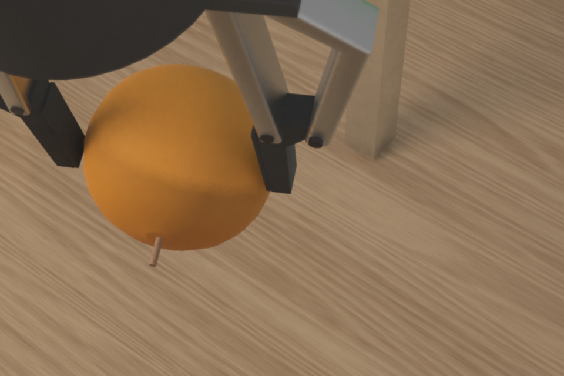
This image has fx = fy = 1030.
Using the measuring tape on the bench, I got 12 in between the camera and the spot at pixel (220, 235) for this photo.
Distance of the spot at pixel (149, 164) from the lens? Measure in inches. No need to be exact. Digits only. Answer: 11
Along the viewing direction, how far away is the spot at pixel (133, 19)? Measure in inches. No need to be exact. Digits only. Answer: 8
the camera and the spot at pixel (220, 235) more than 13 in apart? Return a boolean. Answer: false
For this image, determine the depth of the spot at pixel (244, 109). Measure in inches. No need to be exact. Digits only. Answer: 12
